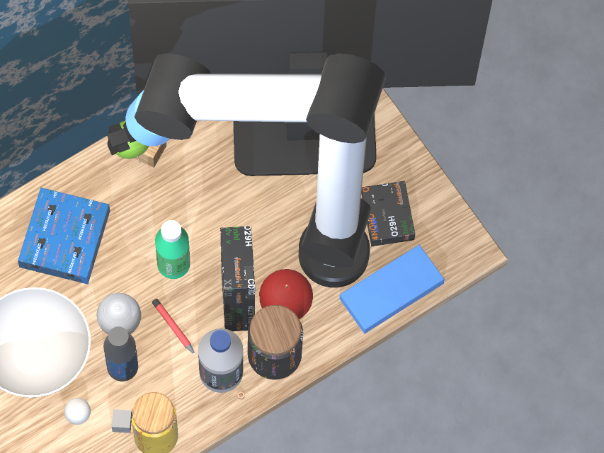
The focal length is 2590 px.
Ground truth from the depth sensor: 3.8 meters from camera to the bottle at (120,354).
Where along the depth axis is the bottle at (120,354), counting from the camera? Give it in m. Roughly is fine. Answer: 3.8
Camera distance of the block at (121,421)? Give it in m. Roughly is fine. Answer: 3.9
